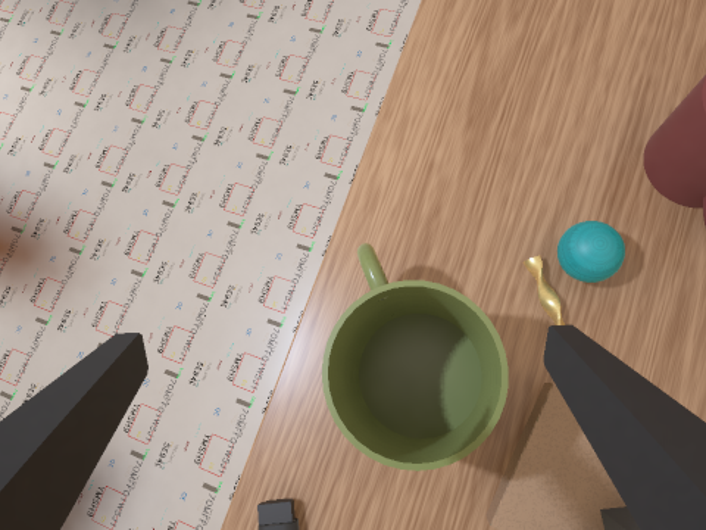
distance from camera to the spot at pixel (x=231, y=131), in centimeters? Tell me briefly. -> Maybe 121.5 centimetres.
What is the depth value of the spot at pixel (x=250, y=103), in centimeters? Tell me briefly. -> Estimated at 122.4 centimetres.
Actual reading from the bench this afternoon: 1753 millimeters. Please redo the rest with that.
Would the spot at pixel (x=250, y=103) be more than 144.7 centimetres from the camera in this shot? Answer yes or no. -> yes
